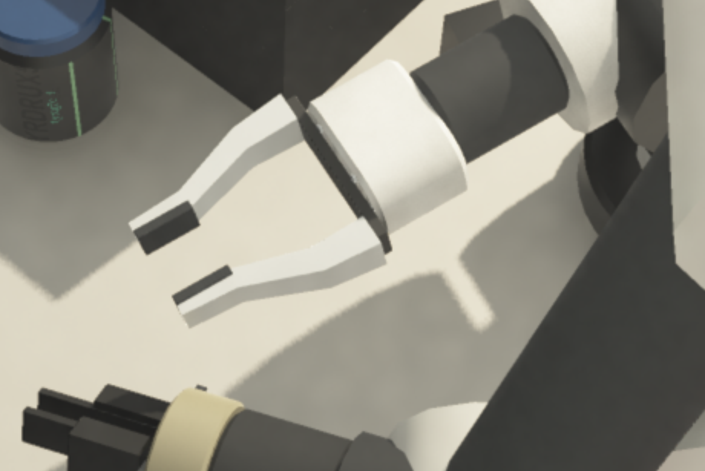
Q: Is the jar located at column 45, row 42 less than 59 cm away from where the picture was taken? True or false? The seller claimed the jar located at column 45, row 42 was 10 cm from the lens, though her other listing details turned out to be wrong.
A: False.
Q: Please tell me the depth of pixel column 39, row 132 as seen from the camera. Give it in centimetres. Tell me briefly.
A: Somewhere near 116.6 cm.
